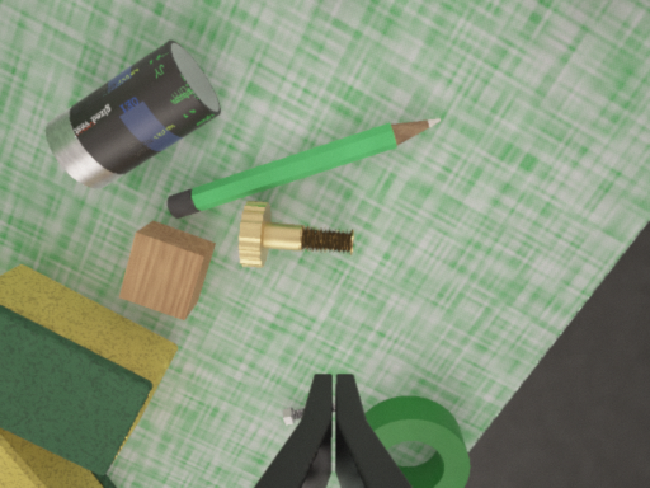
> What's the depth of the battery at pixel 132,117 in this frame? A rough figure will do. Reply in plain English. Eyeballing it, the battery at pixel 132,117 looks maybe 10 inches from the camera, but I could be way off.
Depth: 7 inches.
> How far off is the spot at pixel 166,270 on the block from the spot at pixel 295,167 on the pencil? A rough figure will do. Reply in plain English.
It comes to 3 inches.
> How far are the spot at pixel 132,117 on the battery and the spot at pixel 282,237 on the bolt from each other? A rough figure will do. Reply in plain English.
Straight line: 3 inches.
